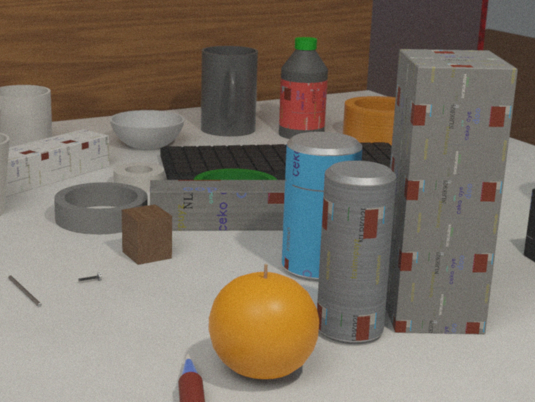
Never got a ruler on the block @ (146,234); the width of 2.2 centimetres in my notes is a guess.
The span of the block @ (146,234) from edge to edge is 4.7 centimetres.
